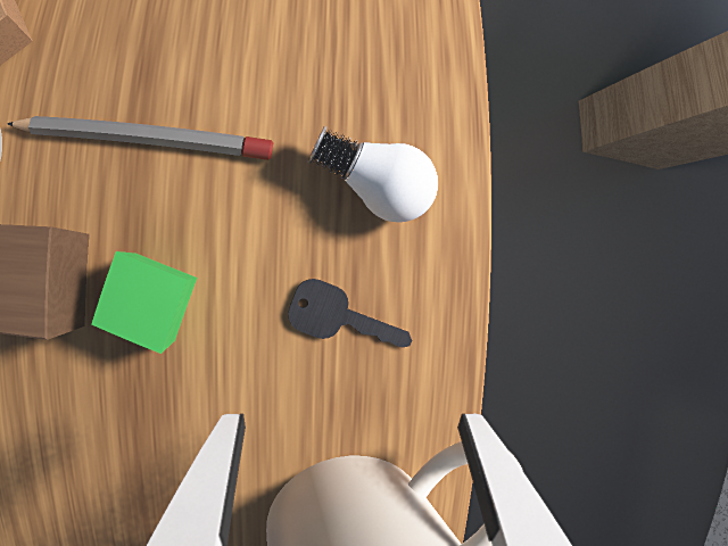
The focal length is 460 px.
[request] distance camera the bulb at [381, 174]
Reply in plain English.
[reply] Roughly 0.168 m from the viewpoint.
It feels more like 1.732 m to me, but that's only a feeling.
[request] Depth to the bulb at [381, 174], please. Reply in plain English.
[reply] Looks like 0.168 m.
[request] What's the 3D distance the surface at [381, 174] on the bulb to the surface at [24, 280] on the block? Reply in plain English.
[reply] My estimate is 0.136 m.
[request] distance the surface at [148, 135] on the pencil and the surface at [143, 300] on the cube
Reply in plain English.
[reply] That's roughly 0.069 m.
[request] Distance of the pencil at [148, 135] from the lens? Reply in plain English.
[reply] 0.166 m, roughly.
